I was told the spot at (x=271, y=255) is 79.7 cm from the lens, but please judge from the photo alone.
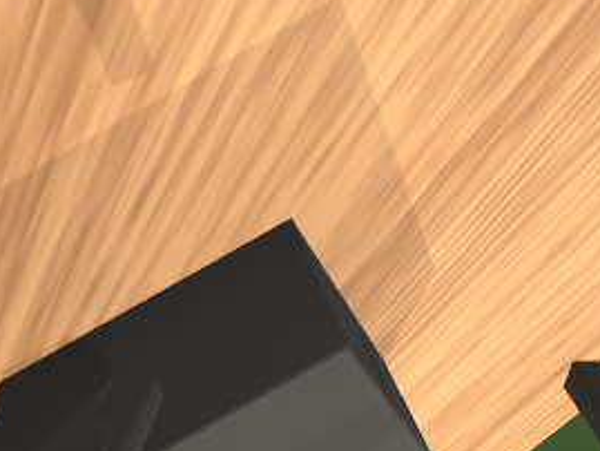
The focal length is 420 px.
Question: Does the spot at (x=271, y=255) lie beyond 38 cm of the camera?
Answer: no

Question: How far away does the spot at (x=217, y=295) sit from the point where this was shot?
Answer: 14.2 cm

